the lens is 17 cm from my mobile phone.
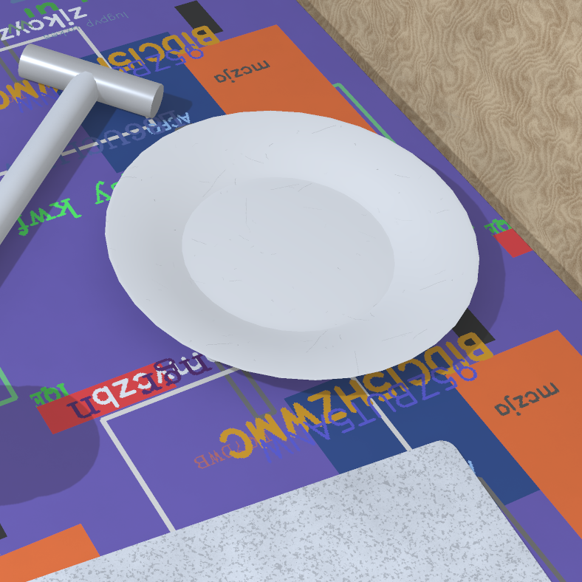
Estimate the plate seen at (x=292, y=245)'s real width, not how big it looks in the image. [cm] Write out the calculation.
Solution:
Depth ≈ 106.4 cm
Edges: (105, 231), (479, 258)
Span in the image = √((479 − 105)² + (258 − 231)²) = 375 px
Focal length ≈ 1550 px
Actual span = depth × span in the image ÷ focal length = 106.4 × 375 ÷ 1550 = 25.7 cm
